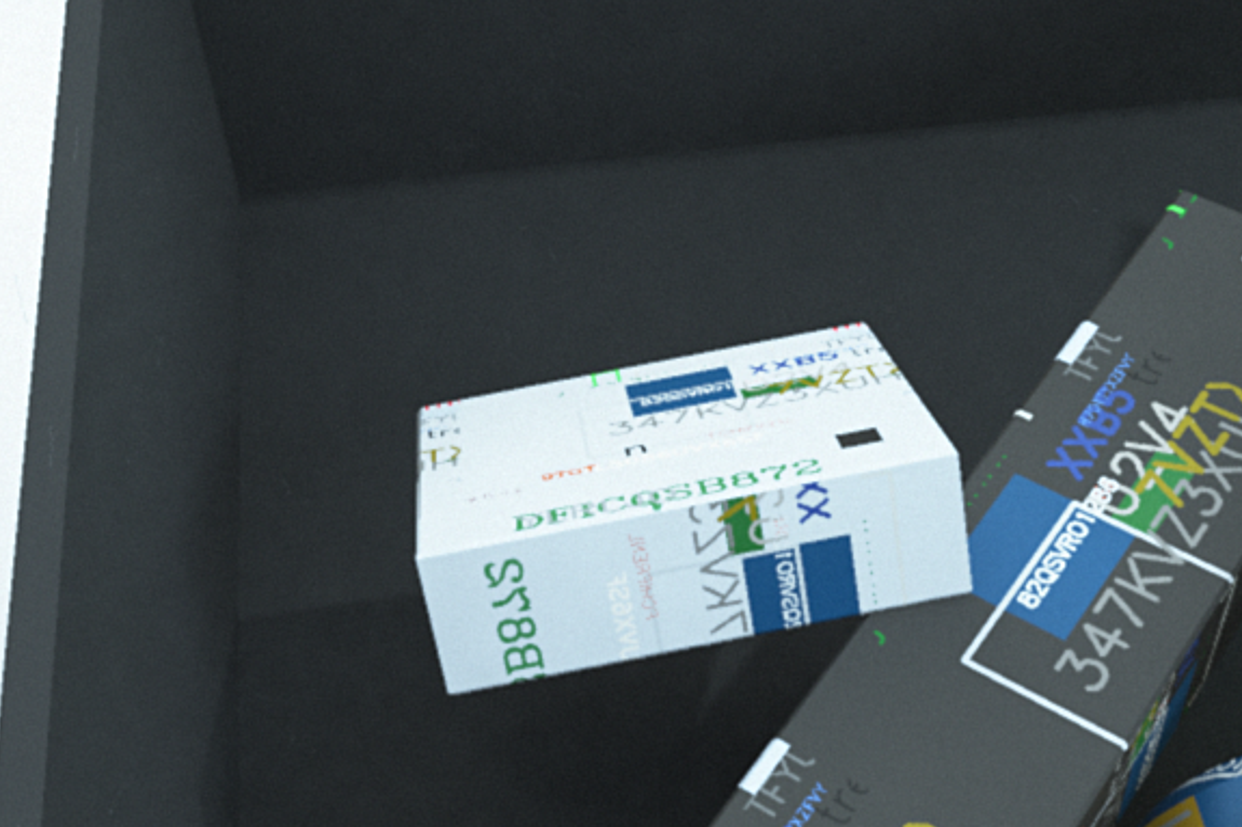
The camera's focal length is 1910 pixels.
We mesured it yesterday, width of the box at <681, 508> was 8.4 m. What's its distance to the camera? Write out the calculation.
8.4 m can't be right, so I'll go by the picture.
Actual size ≈ 8.4 cm
Edges: (418, 555), (954, 449)
Size in pixels = sqrt((954 - 418)^2 + (555 - 449)^2) = 546 px
Distance = focal length * actual size / size in pixels = 1910 * 8.4 / 546 = 29.4 cm
